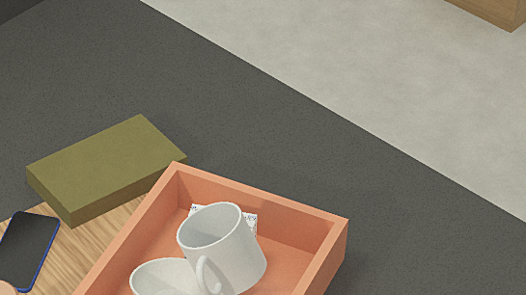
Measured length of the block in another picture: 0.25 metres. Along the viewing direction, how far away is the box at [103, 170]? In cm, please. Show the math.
Actual span ~ 20.6 cm
Opposite edges: (43, 200), (168, 139)
Span in pixels = sqrt((168 - 43)**2 + (200 - 139)**2) = 139 px
Focal length ~ 1390 px
Distance = focal length * actual span / span in pixels = 1390 * 20.6 / 139 = 206.0 cm
